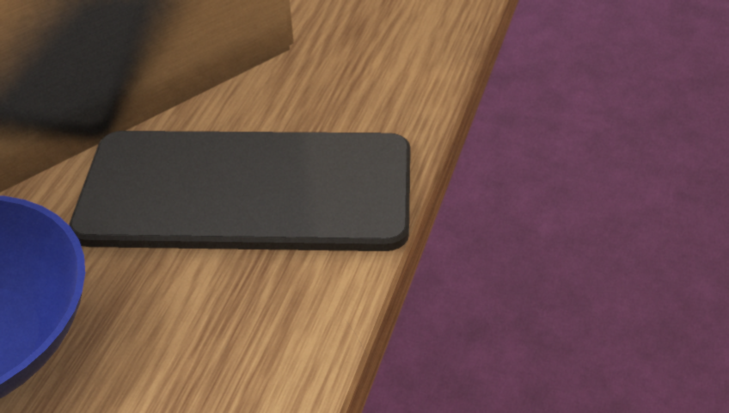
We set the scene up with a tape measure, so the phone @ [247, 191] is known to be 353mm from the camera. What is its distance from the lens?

353mm.

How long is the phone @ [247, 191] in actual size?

Around 124mm.

